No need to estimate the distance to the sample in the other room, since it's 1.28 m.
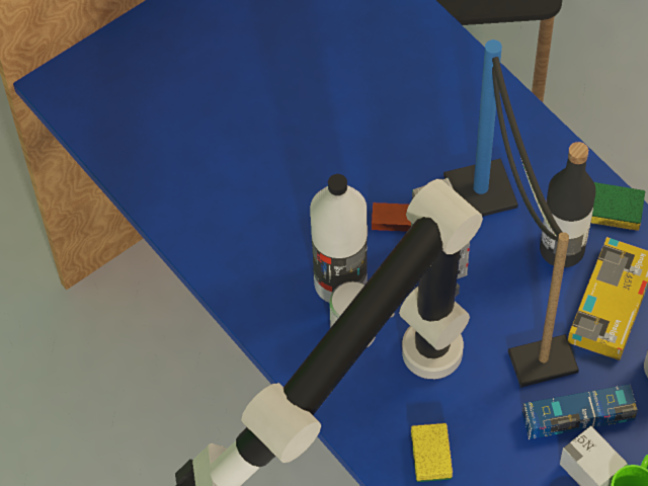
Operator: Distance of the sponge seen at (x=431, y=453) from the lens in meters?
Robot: 3.02 m
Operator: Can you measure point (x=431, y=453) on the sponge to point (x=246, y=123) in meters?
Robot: 0.71 m
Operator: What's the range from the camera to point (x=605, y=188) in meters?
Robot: 3.25 m
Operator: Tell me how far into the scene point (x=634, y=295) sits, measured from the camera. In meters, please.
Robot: 3.14 m
